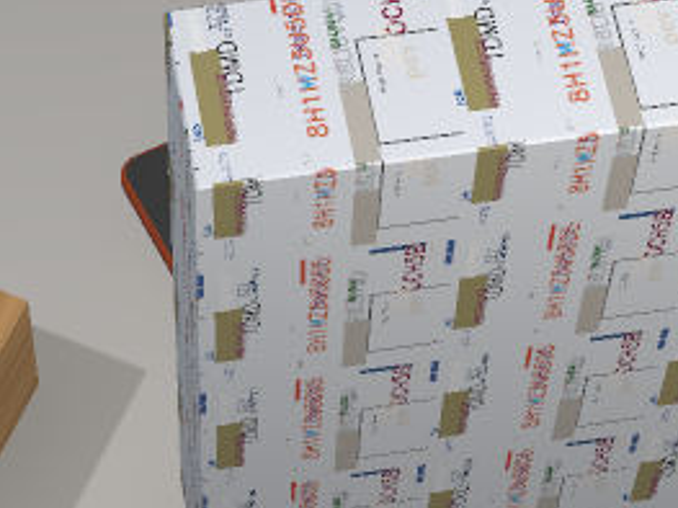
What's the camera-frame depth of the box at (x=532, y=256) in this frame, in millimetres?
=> Roughly 796 mm
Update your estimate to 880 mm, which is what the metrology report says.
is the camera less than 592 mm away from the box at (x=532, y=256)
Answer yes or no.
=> No
